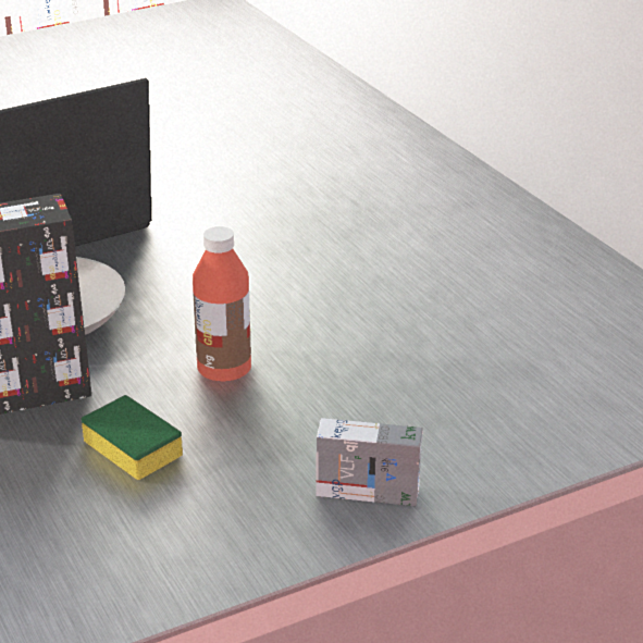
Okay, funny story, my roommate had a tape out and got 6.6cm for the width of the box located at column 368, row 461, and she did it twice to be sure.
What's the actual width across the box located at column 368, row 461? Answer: 6.6cm wide.
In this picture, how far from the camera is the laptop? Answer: The camera is 110.9cm from the laptop.
